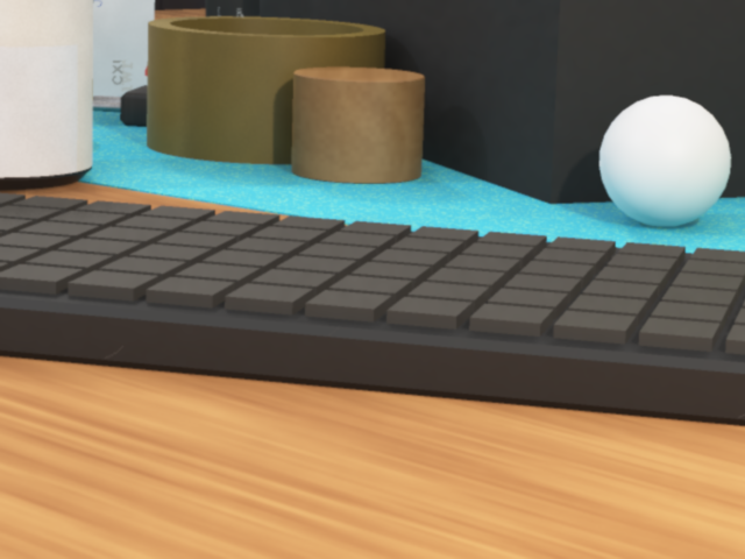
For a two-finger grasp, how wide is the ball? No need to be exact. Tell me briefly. Roughly 4 cm.
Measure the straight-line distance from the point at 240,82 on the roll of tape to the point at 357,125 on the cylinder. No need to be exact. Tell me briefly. Straight line: 6 cm.
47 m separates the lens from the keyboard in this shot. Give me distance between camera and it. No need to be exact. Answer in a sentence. It looks closer to 47 cm, so I'd double-check that 47 m.
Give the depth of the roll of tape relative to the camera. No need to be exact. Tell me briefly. Roughly 79 cm from the viewpoint.
